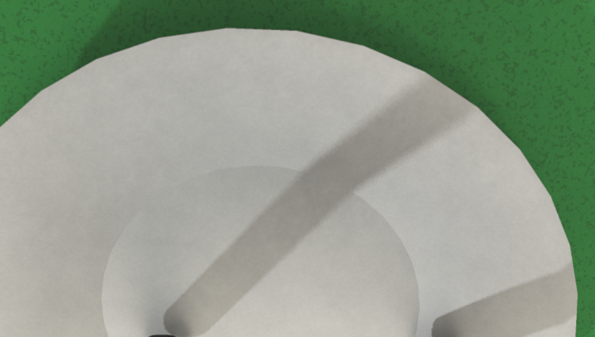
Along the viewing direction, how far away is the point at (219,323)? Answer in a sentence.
That's 14.5 cm.
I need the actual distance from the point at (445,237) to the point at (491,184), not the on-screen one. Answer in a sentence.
It comes to 2.1 cm.
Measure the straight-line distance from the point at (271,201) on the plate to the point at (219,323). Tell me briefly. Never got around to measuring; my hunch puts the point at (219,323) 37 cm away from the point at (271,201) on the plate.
Just about 4.1 cm.
